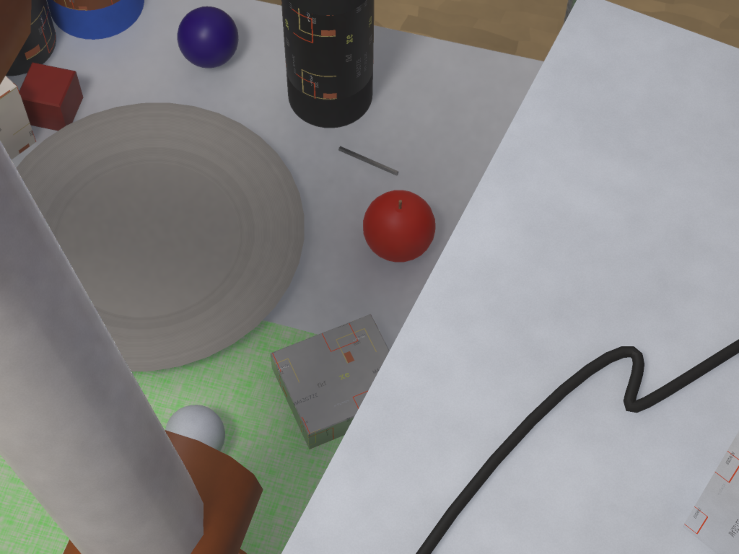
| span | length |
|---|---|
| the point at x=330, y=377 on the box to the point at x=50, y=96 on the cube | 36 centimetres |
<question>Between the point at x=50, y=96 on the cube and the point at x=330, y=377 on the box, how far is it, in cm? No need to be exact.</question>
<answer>36 centimetres</answer>
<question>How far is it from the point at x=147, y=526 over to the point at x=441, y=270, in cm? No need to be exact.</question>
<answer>~21 centimetres</answer>
